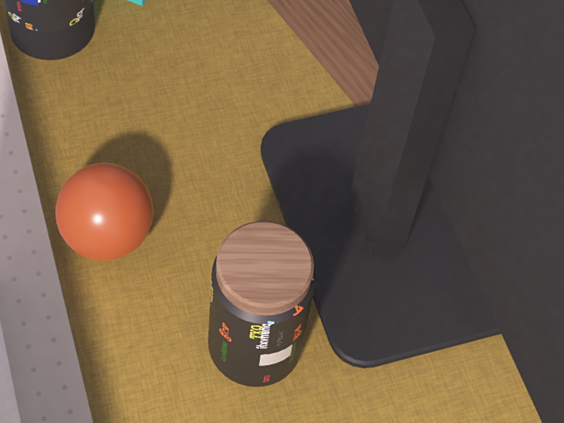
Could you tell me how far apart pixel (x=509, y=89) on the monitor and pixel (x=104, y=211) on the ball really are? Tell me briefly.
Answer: 12.7 inches
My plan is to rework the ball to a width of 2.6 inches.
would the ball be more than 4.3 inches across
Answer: No.
